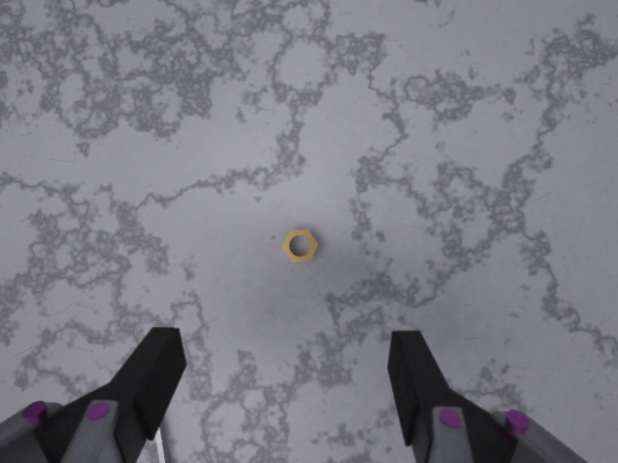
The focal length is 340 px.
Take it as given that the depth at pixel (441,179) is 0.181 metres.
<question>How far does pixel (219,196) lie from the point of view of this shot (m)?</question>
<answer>0.183 metres.</answer>
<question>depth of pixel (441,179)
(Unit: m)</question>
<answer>0.181 metres.</answer>
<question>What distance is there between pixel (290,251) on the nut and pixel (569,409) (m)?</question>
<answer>I get 0.164 metres.</answer>
